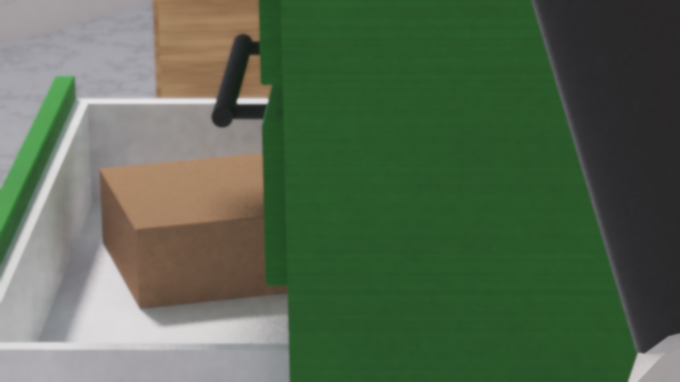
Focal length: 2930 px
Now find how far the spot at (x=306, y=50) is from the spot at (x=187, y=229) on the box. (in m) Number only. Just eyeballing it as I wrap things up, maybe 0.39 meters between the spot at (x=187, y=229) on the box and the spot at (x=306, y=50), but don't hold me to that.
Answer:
0.31
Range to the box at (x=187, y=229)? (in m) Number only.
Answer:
1.56
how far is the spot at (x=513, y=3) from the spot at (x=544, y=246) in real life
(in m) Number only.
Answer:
0.11
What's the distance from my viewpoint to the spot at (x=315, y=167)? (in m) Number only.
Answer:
1.29
